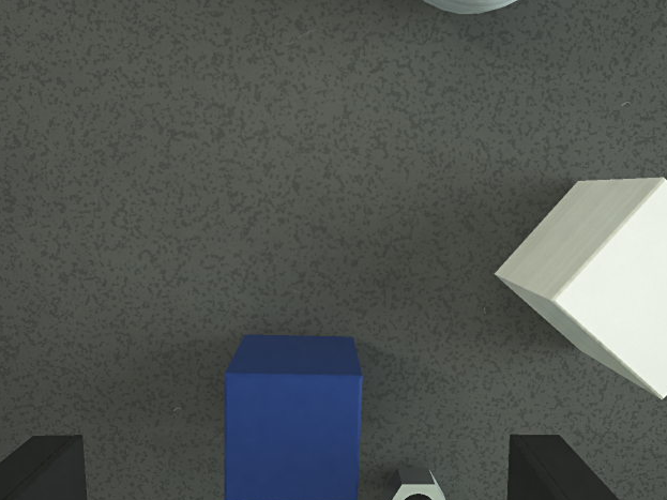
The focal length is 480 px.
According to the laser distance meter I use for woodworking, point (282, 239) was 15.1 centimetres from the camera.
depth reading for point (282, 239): 15.1 centimetres
